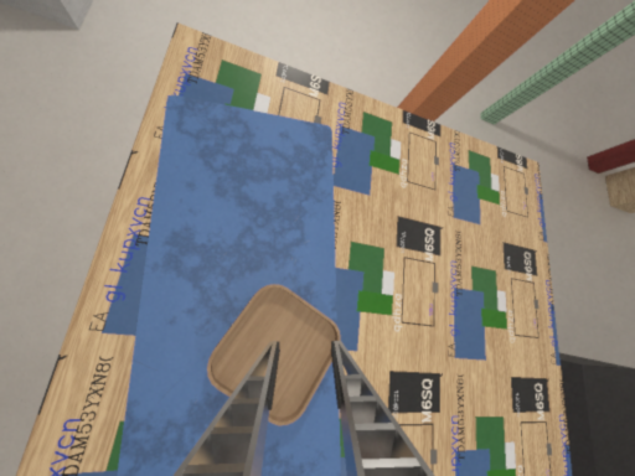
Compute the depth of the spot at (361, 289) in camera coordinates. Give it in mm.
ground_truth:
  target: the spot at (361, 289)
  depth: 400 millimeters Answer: 400
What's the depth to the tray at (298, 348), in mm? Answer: 347
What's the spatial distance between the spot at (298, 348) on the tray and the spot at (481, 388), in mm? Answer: 357
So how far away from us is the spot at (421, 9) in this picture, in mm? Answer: 2287
